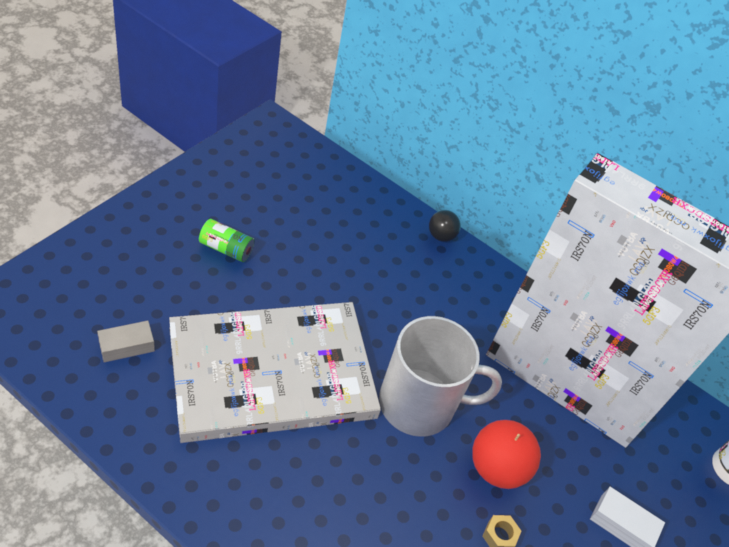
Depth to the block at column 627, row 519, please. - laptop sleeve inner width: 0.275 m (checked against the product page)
0.848 m.
